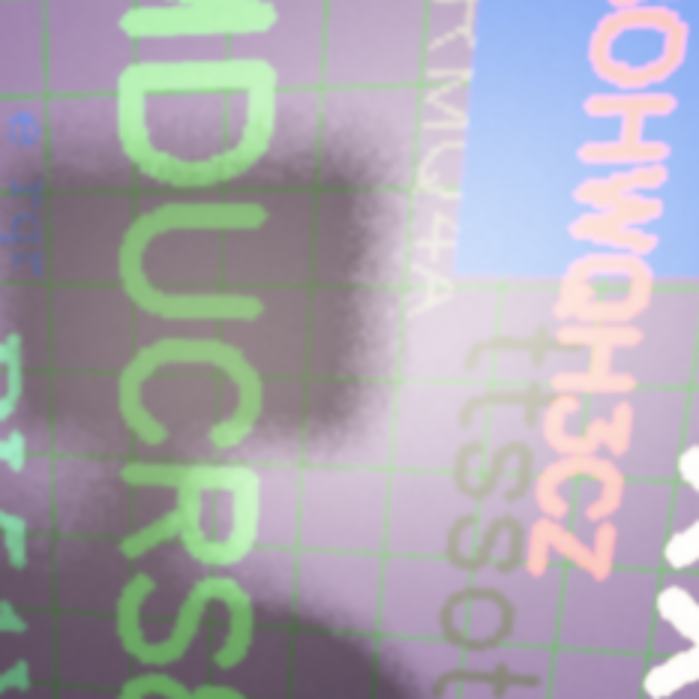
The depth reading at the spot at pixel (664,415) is 0.109 meters.
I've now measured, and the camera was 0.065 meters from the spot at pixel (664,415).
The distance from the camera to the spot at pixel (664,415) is 0.065 meters.
